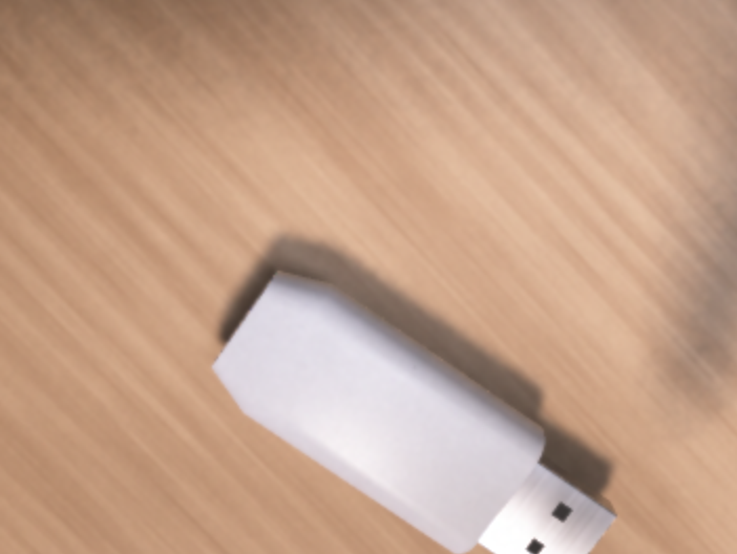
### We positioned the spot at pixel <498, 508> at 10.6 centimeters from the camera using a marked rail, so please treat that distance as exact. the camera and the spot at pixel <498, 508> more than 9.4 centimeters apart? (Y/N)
Y

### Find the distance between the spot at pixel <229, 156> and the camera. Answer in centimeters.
Roughly 10.7 centimeters

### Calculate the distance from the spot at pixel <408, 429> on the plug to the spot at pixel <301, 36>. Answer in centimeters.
Roughly 3.8 centimeters

